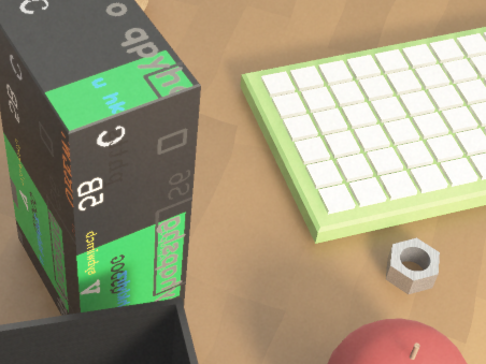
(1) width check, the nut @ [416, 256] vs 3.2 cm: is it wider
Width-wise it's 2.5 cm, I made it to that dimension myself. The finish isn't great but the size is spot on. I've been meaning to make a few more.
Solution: No.
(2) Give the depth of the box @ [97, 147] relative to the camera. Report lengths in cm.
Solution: 38.7 cm.
